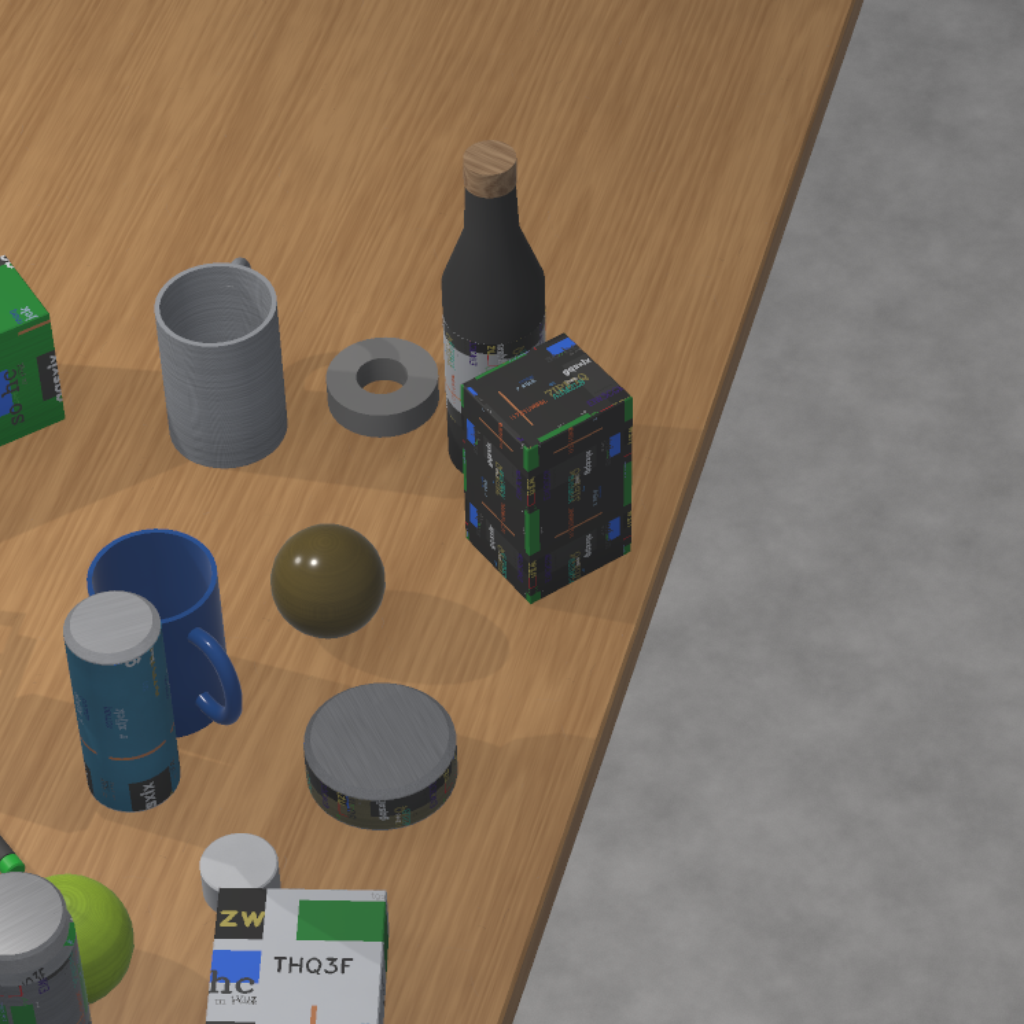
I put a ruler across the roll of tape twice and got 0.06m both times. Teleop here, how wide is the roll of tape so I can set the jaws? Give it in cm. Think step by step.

Real size = 6.0 cm (your figure)
No estimate is needed, so the answer is 6.0 cm.
